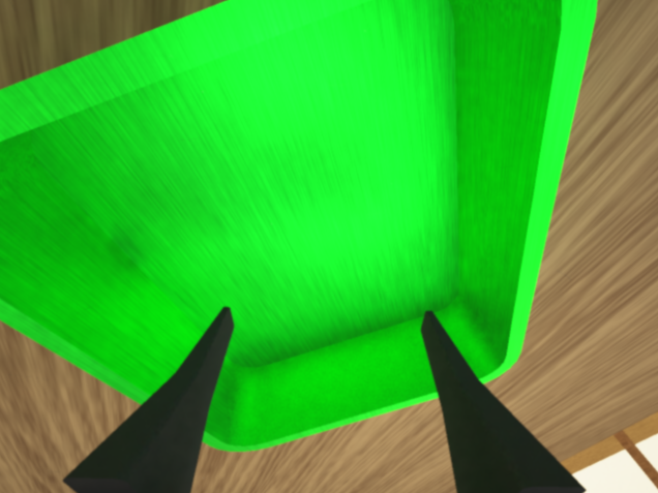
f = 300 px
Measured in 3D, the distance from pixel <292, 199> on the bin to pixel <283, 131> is 1.3 in.
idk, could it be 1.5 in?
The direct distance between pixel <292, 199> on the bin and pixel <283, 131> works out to 1.3 in.
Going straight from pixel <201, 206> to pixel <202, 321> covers 3.2 in.
